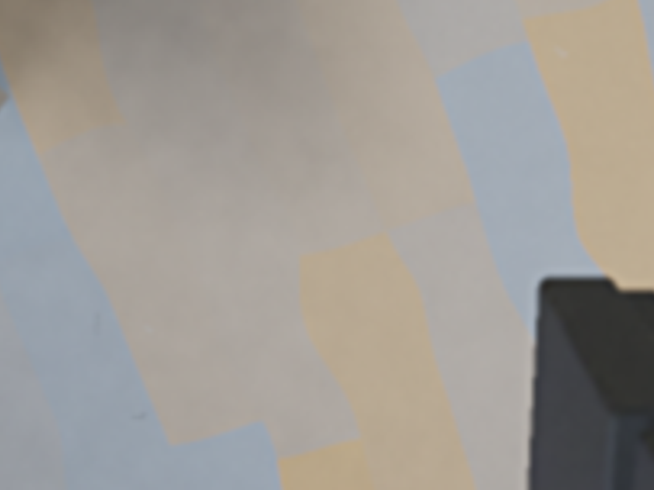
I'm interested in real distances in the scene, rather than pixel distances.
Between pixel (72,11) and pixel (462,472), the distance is 3.5 inches.
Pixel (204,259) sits 7.5 inches from the camera.
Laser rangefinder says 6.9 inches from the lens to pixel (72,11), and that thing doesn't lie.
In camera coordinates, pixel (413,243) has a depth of 7.4 inches.
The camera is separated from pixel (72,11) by 6.9 inches.
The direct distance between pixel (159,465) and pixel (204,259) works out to 1.3 inches.
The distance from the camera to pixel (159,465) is 7.7 inches.
